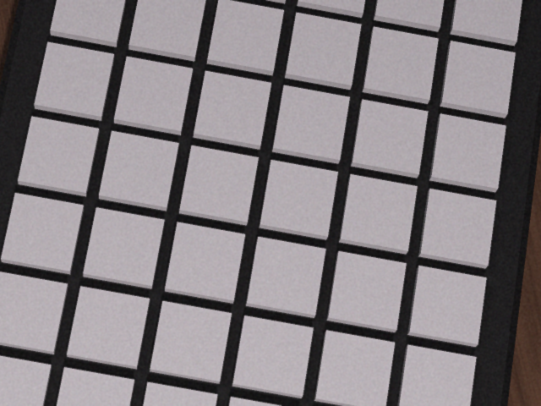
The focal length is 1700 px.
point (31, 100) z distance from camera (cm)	40.2
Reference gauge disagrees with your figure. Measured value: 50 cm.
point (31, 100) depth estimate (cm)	50
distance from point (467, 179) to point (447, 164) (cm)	0.7
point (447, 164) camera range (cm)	50.2
